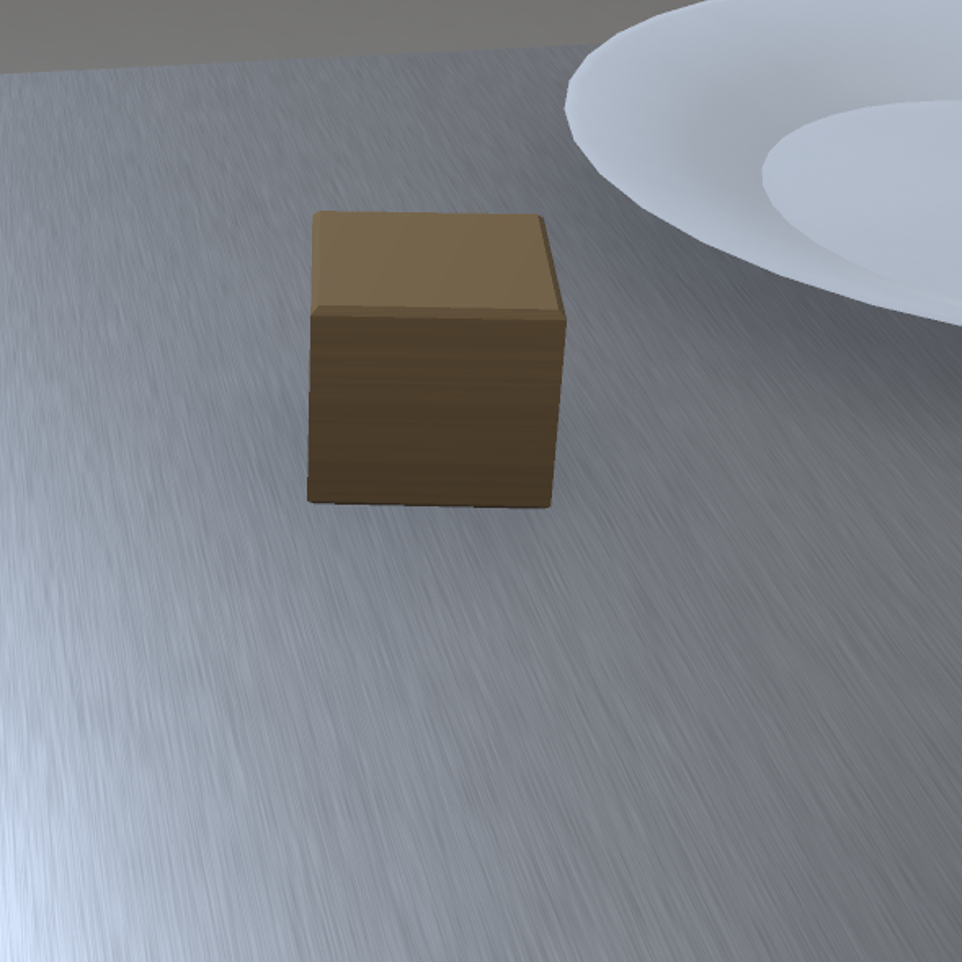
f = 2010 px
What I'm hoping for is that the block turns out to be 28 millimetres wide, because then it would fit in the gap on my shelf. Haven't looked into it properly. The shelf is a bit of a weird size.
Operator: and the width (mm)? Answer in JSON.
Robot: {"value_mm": 38}
